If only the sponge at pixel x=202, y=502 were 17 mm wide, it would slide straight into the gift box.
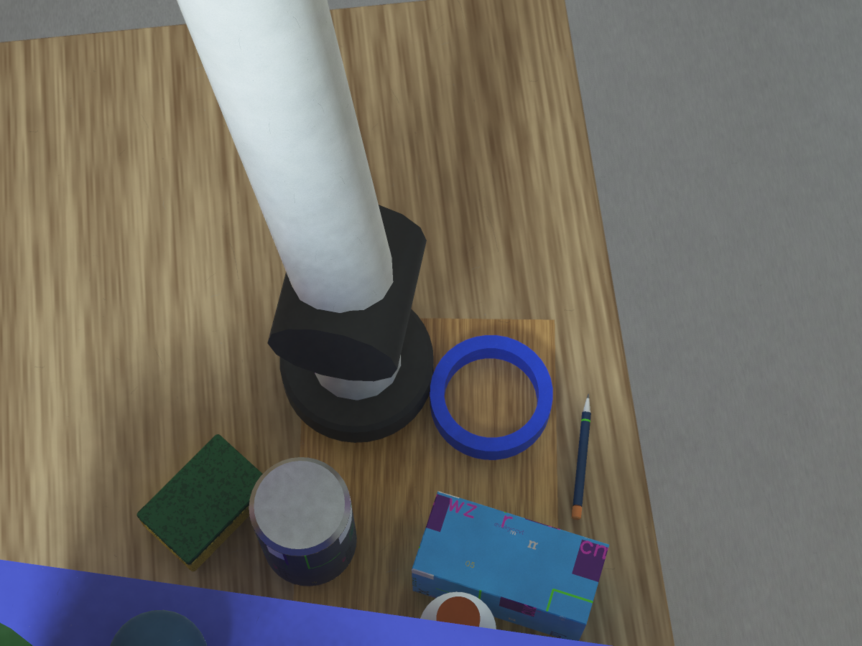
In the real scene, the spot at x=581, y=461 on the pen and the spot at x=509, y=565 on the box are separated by 138 mm, point to point.
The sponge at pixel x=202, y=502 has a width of 63 mm.
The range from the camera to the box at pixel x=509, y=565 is 1183 mm.
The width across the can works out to 71 mm.
